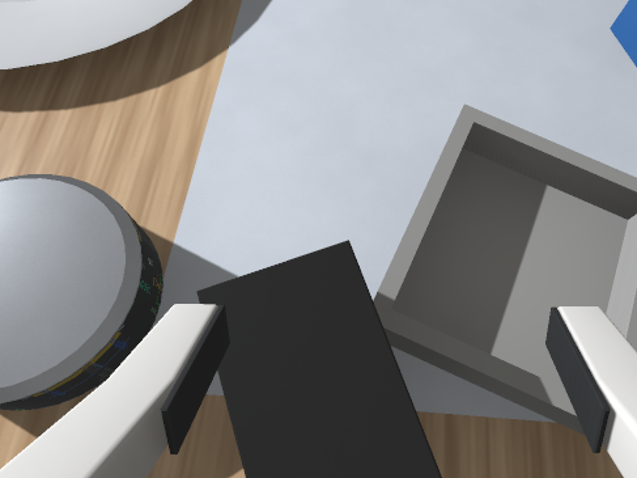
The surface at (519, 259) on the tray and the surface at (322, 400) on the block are 12.8 centimetres apart.
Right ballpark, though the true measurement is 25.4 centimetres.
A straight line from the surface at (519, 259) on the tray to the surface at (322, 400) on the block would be 25.4 centimetres long.
